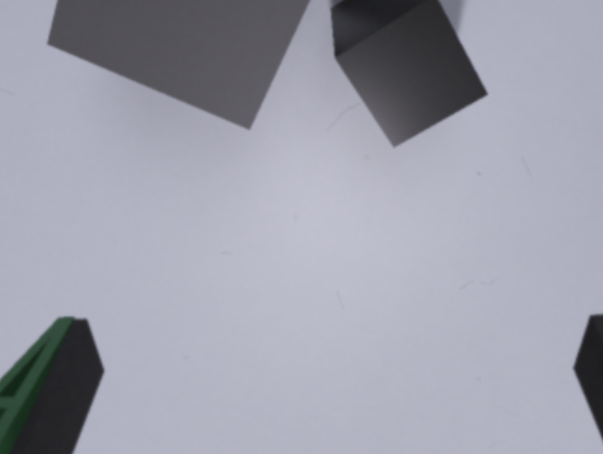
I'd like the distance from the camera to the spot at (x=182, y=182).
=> around 24.7 cm
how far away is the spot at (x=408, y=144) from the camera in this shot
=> around 23.5 cm
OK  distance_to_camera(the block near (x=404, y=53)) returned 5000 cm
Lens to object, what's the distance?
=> Roughly 16.8 cm. The 5000 cm figure must have the wrong number or unit.
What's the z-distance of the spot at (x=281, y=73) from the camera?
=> around 22 cm
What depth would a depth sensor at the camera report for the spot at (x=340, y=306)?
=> around 28.4 cm
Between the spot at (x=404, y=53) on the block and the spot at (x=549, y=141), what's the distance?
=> around 9.5 cm
